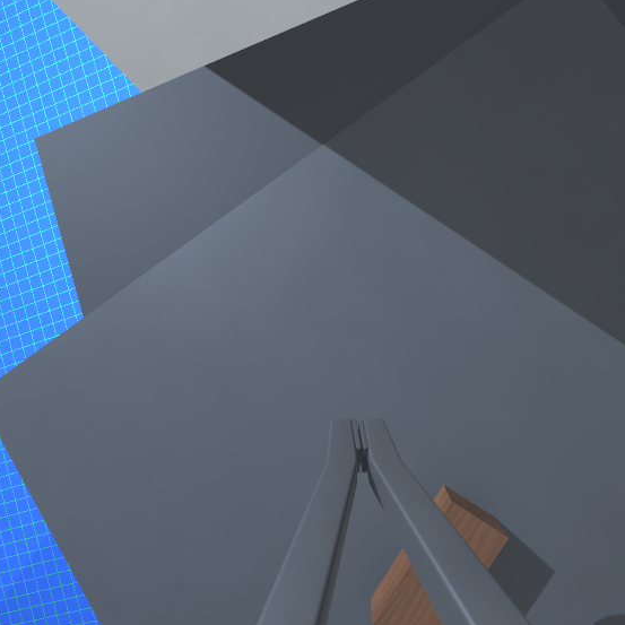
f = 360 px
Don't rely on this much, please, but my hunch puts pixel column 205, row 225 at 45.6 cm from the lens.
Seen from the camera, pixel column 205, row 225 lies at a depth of 22.6 cm.
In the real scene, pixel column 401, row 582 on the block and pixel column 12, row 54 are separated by 188.6 cm, point to point.
